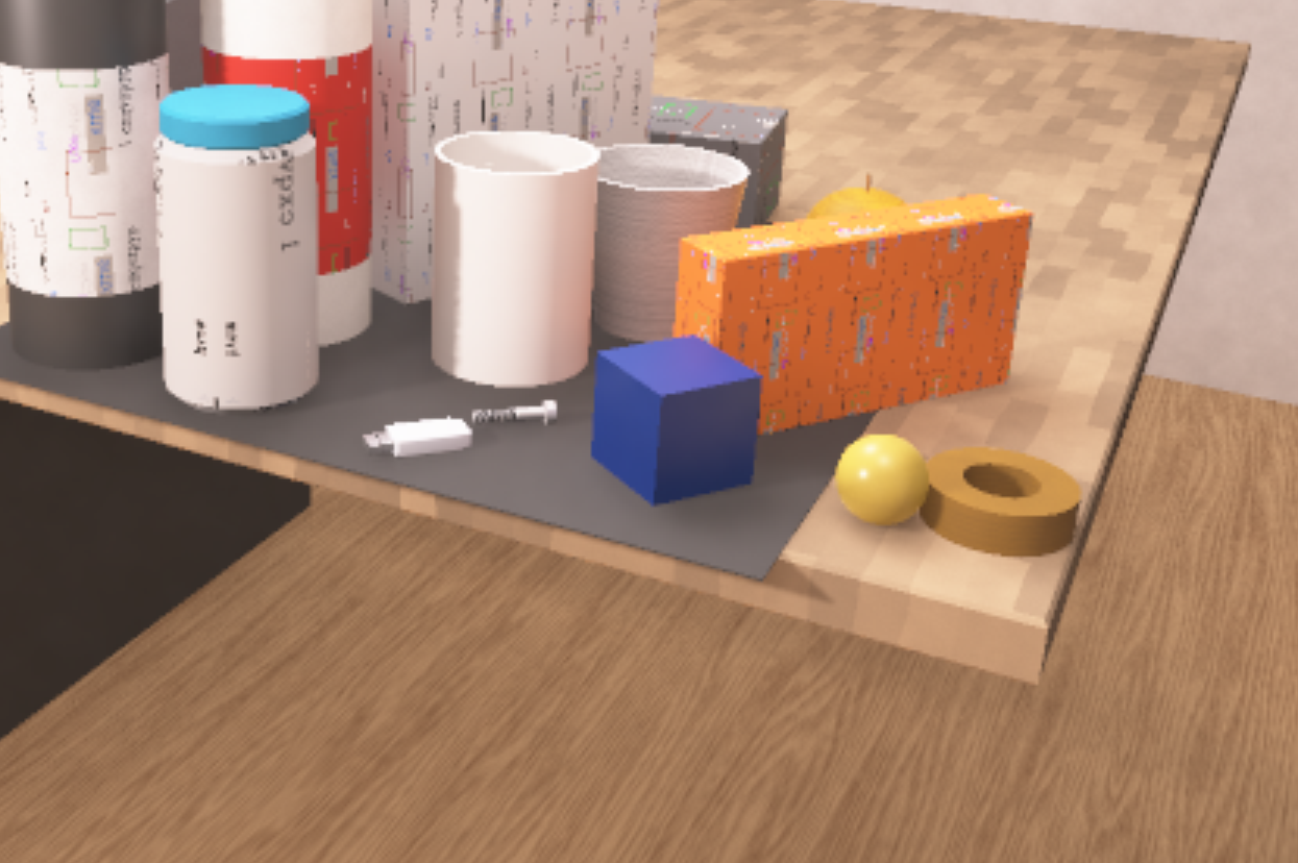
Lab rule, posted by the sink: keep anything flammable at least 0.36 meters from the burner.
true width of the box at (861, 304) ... 0.098 meters
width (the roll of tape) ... 0.059 meters
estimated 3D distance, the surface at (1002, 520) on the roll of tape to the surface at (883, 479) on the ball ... 0.05 meters
